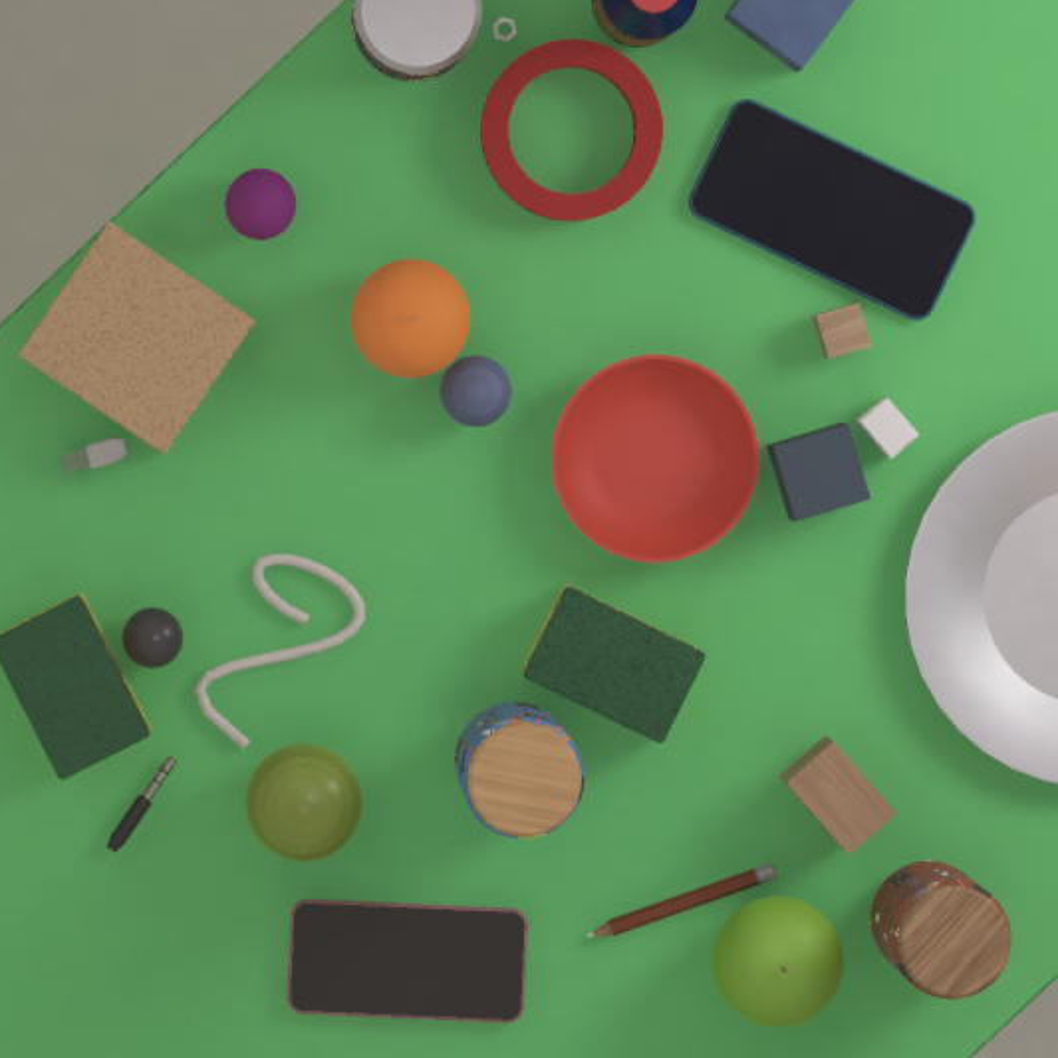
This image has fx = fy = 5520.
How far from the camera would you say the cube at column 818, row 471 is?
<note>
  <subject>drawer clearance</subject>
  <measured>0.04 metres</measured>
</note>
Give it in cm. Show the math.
True span ≈ 4.9 cm
Endpoints: (778, 484), (858, 460)
Span in pixels = √((858 - 778)² + (484 - 460)²) = 84 px
Depth = focal length × true span / span in pixels = 5520 × 4.9 / 84 = 322.0 cm
